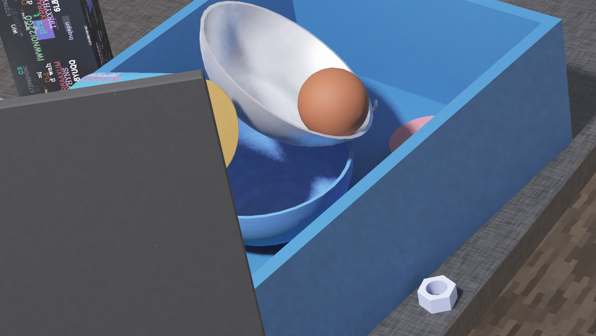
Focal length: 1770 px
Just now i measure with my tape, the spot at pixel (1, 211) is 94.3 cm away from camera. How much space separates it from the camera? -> 94.3 cm
